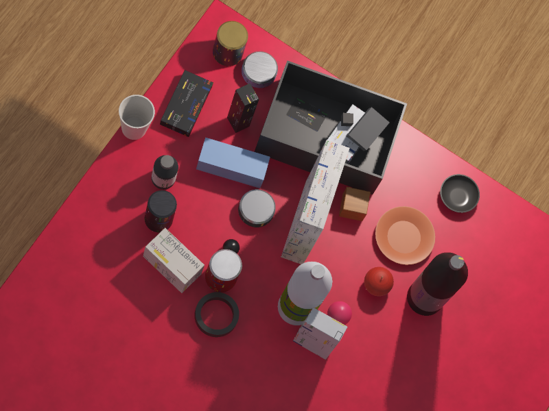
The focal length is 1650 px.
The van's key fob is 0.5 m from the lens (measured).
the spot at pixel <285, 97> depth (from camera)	3.98 m
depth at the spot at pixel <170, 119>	3.89 m
